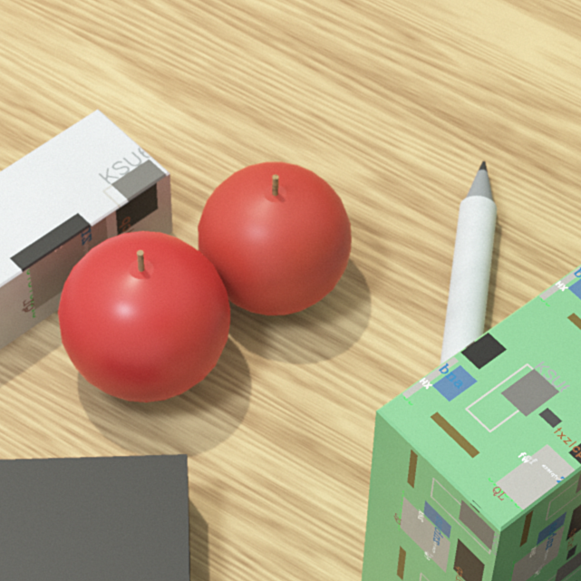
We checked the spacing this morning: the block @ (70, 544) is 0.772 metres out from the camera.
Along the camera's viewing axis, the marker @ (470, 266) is 0.87 metres out.
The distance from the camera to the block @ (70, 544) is 0.772 metres.
